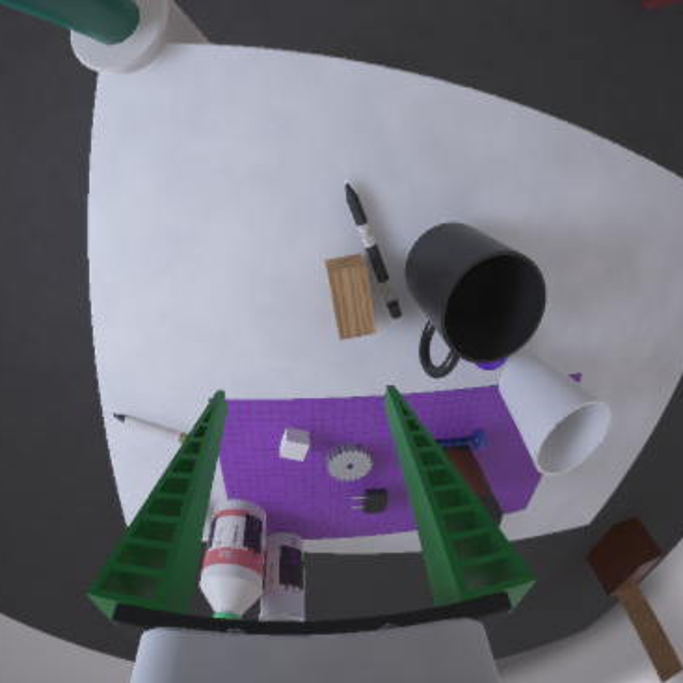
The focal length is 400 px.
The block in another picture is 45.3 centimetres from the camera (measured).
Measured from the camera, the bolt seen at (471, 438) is 43.5 centimetres away.
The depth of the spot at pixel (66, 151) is 86.7 centimetres.
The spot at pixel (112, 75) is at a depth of 23.5 centimetres.
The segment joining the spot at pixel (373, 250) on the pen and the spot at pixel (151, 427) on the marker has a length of 29.4 centimetres.
